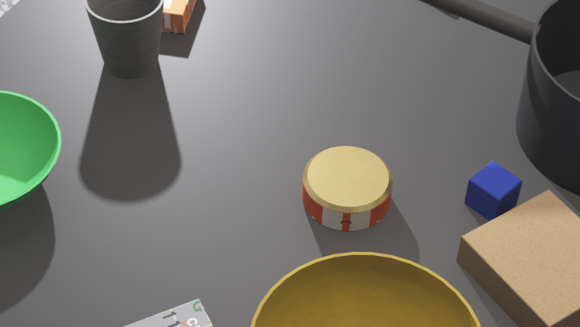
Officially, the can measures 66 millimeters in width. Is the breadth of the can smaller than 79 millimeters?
Yes.
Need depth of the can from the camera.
That's 825 millimeters.
